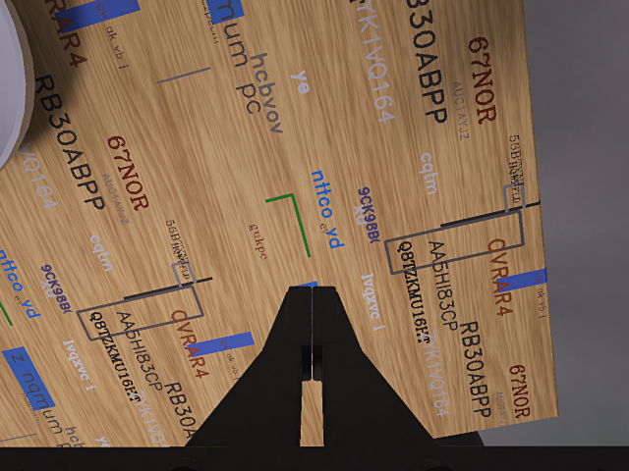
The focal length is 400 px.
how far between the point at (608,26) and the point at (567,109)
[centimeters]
About 18.3 cm apart.
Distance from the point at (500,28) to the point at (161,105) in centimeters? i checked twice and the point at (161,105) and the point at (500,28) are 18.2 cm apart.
18.2 cm
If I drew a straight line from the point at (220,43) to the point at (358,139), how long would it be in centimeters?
Straight line: 8.8 cm.
